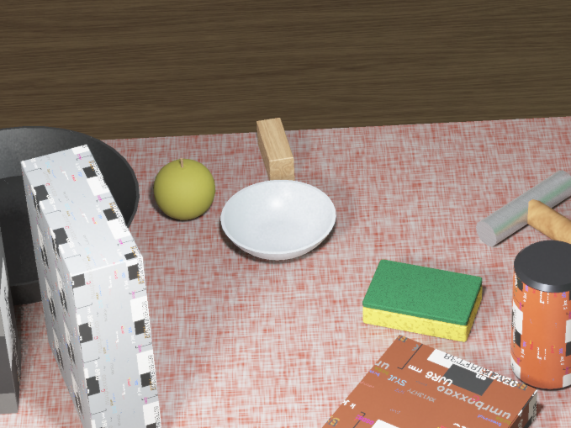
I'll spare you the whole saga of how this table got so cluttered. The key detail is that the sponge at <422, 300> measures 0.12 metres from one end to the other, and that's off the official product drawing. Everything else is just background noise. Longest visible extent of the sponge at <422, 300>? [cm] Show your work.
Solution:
Real size: about 12.0 cm, as given
Answer: 12.0 cm
